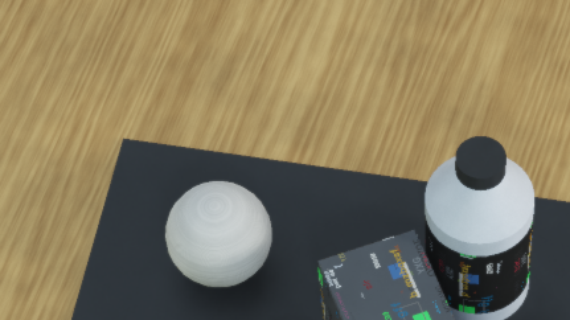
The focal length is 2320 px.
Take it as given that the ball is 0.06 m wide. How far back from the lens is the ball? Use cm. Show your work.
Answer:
Physical size: about 6.0 cm (your figure)
Endpoints: (165, 234), (271, 234)
Size in pixels = 271 - 165 = 106 px
Depth = focal length * physical size / size in pixels = 2320 * 6.0 / 106 = 131.3 cm
